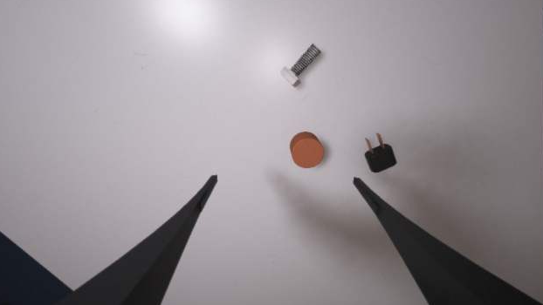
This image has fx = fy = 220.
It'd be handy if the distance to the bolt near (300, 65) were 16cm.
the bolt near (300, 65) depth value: 20.2cm
